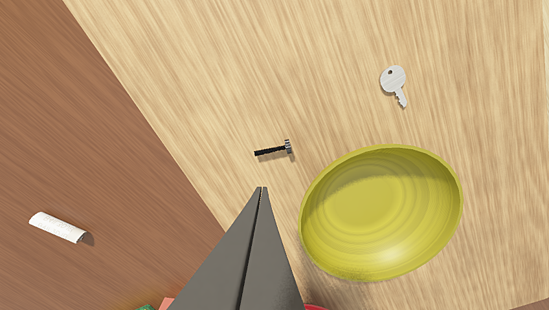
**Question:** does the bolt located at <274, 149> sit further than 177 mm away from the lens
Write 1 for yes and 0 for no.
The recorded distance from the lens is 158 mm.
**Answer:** 0

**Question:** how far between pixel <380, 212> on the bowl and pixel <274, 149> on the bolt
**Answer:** approx. 110 mm

